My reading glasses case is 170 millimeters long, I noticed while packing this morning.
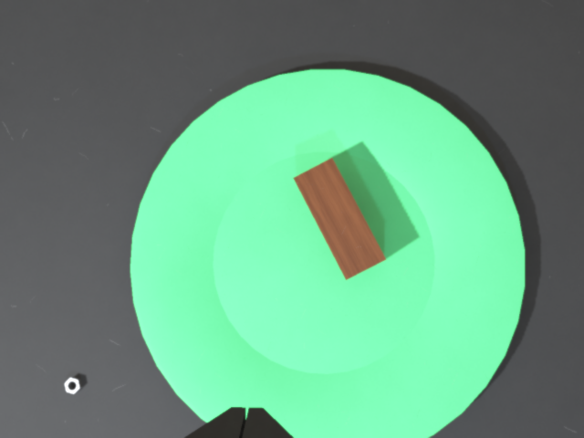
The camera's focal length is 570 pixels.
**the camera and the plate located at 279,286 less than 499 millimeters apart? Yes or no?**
Yes.

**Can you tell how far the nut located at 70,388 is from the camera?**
Somewhere near 401 millimeters.

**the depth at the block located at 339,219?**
Approximately 367 millimeters.

